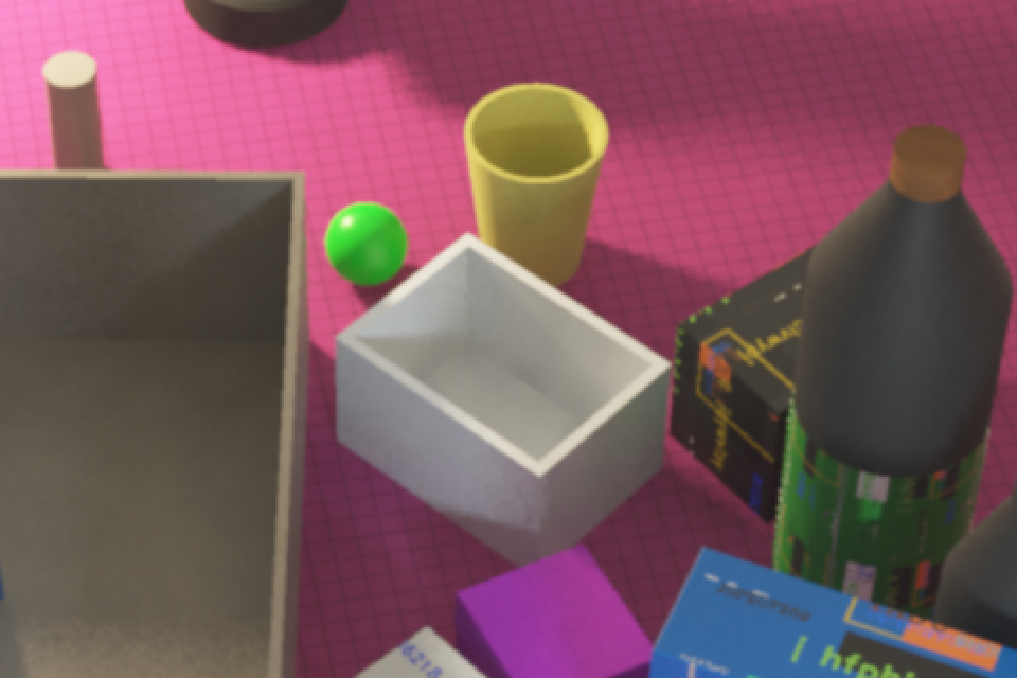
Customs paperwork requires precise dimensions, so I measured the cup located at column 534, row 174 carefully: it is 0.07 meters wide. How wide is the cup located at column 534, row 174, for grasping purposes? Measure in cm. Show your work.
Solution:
True size: about 7.0 cm, as given
There's nothing to calculate: the width is 7.0 cm.
